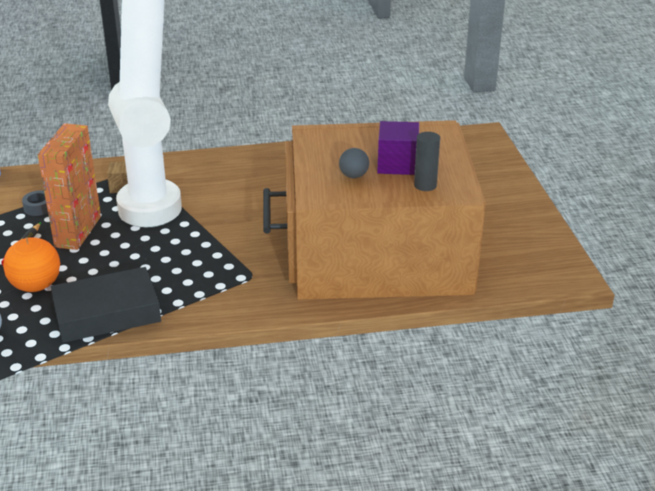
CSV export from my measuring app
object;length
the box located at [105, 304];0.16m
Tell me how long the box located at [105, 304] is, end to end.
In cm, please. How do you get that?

Real span = 16.0 cm (as stated)
There's nothing to calculate: the length is 16.0 cm.
